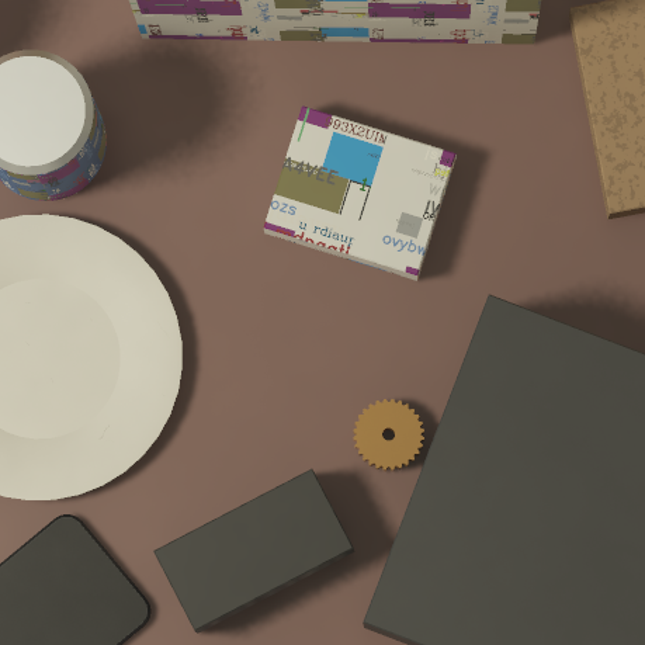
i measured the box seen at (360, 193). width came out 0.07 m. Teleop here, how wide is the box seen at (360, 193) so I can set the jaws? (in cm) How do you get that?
Actual size ≈ 7.0 cm (from the question)
There's nothing to calculate: the width is 7.0 cm.
